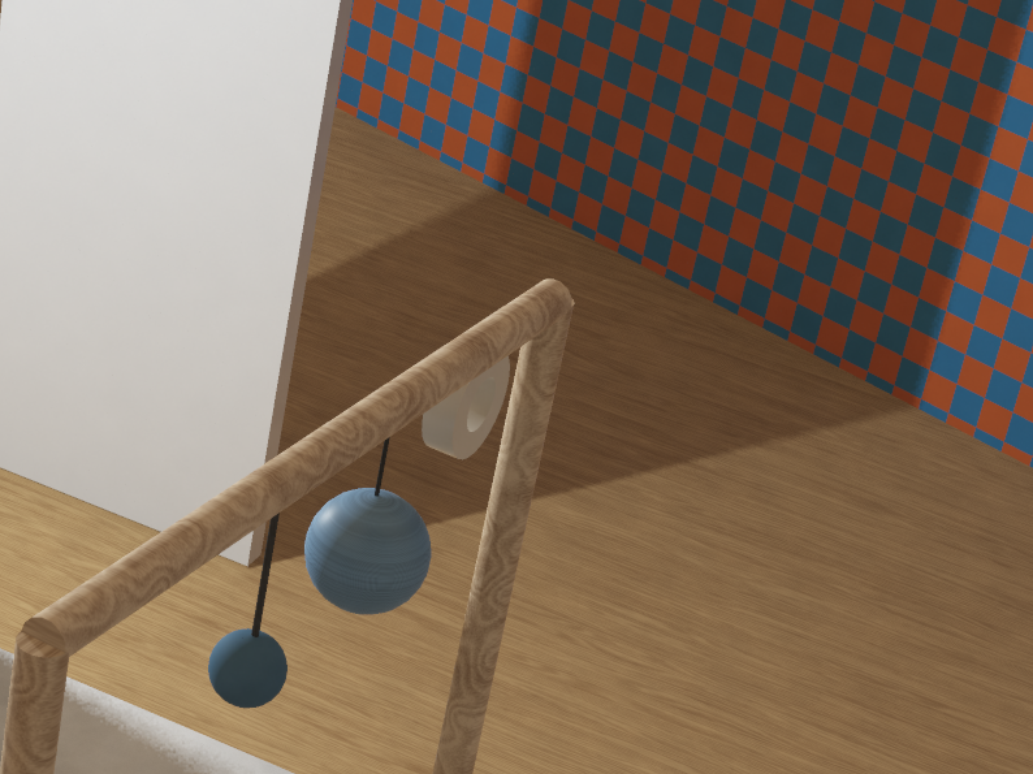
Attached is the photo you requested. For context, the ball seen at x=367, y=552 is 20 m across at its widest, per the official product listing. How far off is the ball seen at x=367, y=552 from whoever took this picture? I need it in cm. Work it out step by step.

20 m can't be right, so I'll go by the picture.
Physical span ~ 6.6 cm
Edges: (322, 507), (412, 596)
Span in pixels = sqrt((412 - 322)**2 + (596 - 507)**2) = 127 px
Focal length ~ 3010 px
Depth = focal length * physical span / span in pixels = 3010 * 6.6 / 127 = 156.4 cm
